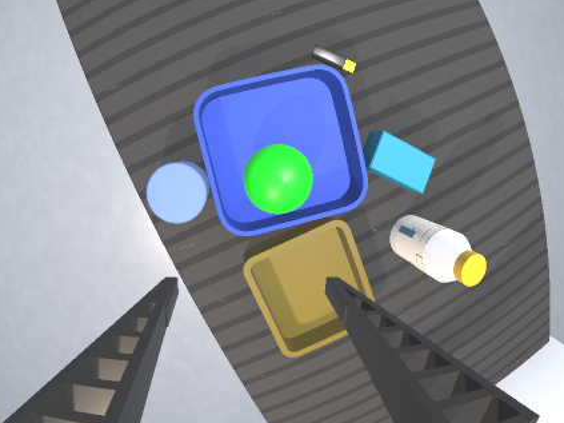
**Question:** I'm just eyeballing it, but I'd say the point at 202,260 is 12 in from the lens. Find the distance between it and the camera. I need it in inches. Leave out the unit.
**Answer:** 14.6

